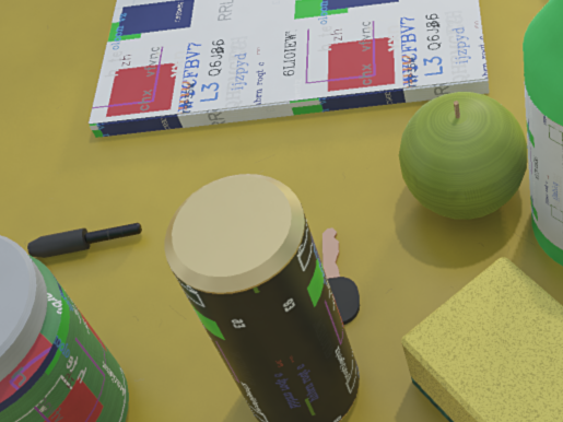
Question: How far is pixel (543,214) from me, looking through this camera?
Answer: 46 centimeters.

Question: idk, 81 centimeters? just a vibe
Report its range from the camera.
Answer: 46 centimeters.

